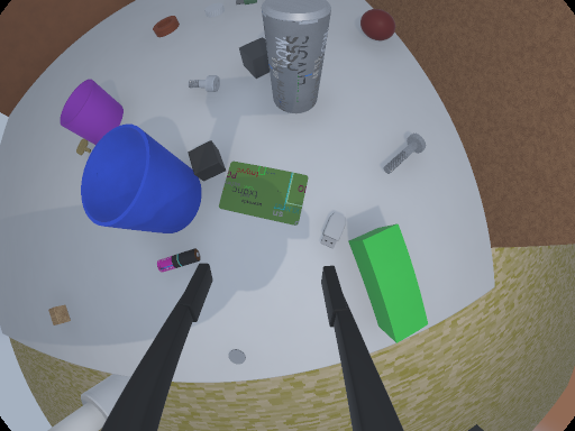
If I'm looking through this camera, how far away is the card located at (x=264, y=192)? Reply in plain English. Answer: Roughly 22.4 cm from the viewpoint.
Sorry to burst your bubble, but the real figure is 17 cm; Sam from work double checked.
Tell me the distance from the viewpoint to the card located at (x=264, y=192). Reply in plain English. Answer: 17 cm from the camera.
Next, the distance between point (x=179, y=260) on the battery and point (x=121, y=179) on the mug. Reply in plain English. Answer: Straight line: 8.2 cm.
